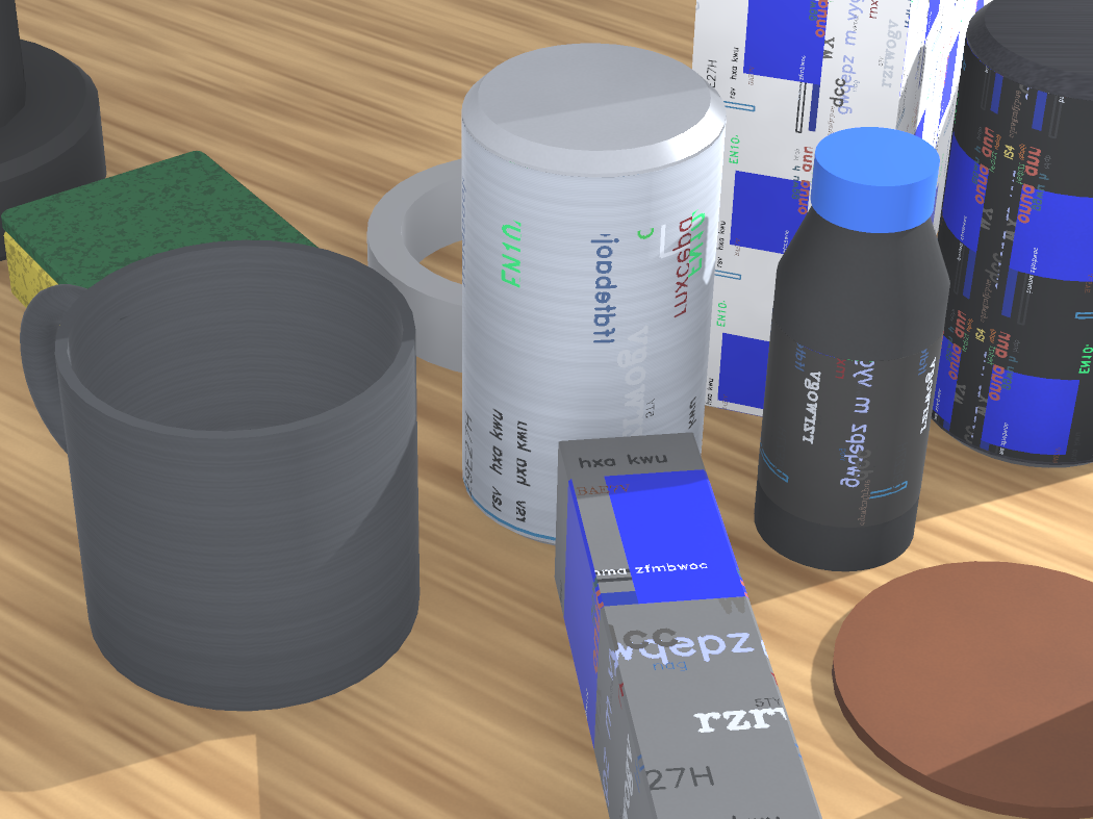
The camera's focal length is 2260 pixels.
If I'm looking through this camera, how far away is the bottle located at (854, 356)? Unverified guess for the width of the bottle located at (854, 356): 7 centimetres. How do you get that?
Actual size ≈ 4.2 cm
Edge pixels: (770, 337), (939, 360)
Apparent size = √((939 - 770)² + (360 - 337)²) = 171 px
Depth = focal length × actual size / apparent size = 2260 × 4.2 / 171 = 55.5 cm
